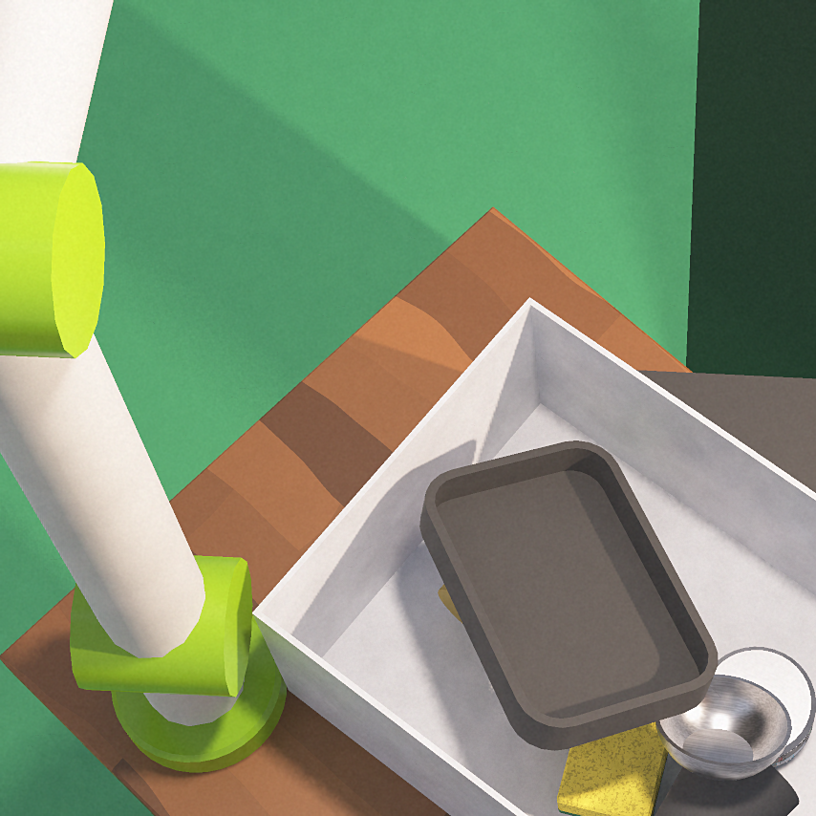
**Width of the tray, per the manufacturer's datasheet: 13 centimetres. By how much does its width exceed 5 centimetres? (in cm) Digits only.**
8

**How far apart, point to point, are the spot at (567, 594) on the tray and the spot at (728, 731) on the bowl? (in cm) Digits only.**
12

